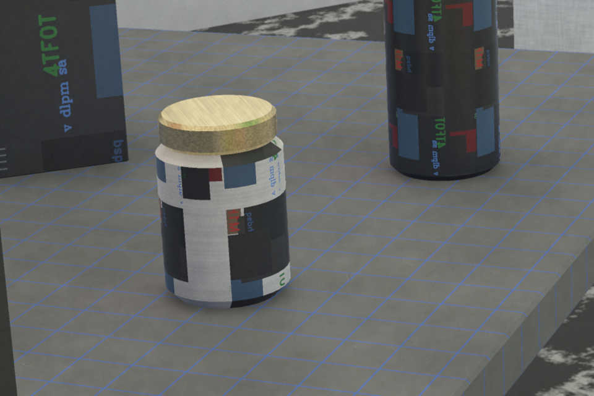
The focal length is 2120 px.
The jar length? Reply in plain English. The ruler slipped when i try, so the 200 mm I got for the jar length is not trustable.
Looks like 109 mm.
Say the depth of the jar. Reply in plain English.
1042 mm, roughly.
